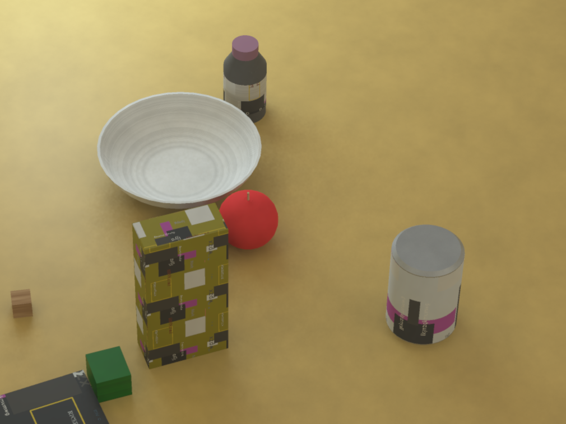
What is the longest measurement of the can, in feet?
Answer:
0.4 feet
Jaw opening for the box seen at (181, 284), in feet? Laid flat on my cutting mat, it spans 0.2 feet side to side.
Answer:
0.2 feet
